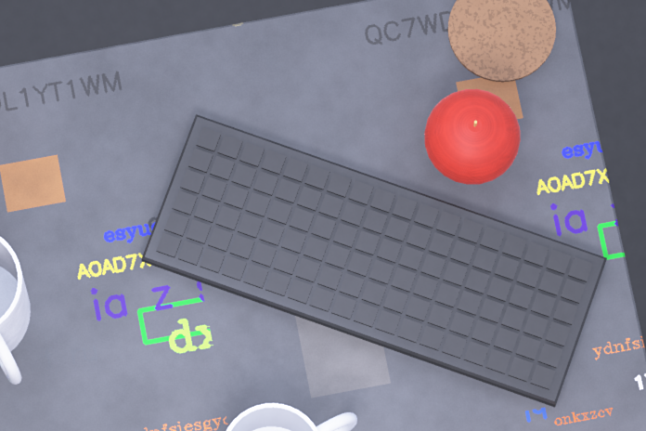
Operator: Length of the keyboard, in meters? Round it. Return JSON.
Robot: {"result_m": 0.4}
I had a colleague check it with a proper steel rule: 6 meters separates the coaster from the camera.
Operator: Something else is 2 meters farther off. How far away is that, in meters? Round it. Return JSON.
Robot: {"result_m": 8}
